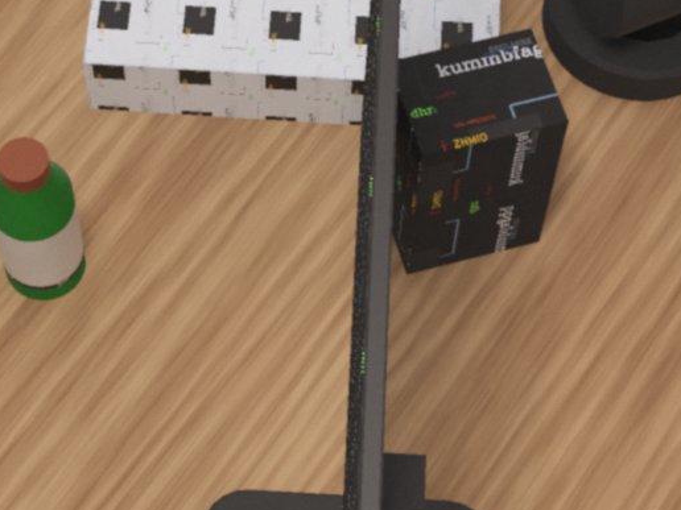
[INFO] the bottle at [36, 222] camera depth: 1188 millimetres
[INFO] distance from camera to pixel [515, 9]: 1384 millimetres
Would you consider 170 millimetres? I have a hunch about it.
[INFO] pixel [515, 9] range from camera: 1384 millimetres
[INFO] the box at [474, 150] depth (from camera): 1168 millimetres
